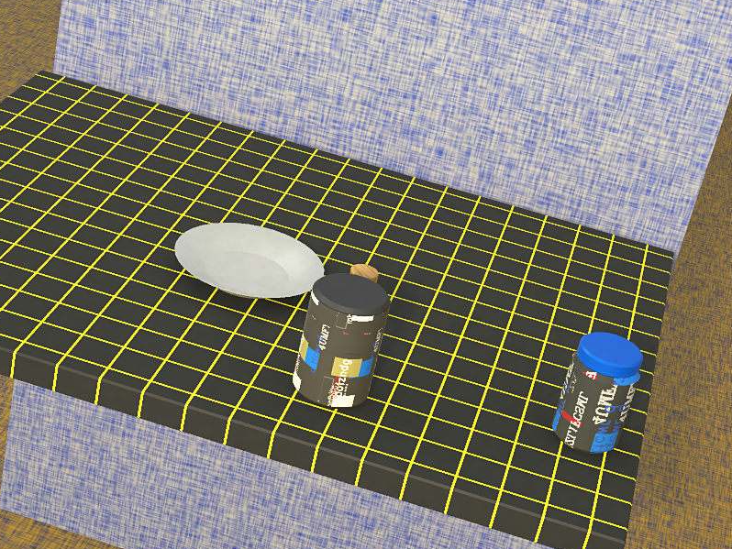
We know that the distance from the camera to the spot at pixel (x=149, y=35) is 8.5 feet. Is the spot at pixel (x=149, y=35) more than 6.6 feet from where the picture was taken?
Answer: yep
